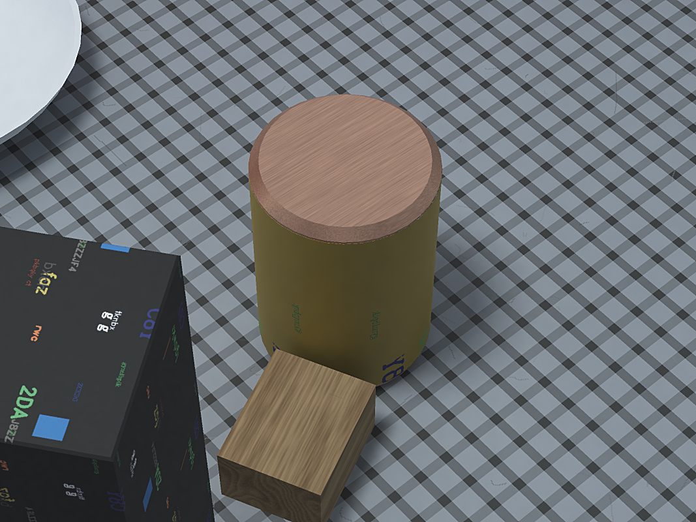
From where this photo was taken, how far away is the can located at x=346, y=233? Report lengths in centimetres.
59.7 centimetres
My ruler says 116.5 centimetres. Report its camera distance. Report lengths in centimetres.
116.5 centimetres
